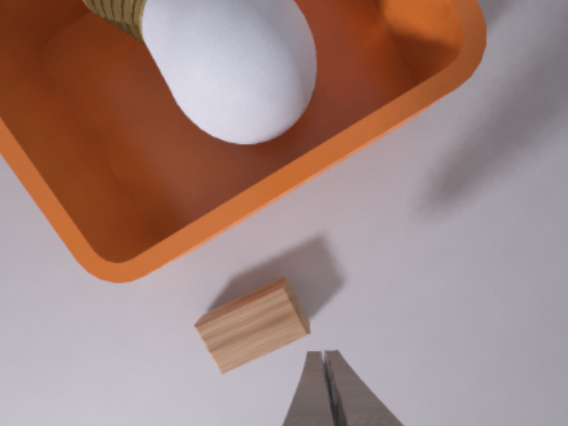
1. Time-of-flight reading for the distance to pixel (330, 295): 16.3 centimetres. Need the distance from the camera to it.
16.3 centimetres
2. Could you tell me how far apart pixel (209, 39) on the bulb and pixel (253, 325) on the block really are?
About 11.6 centimetres
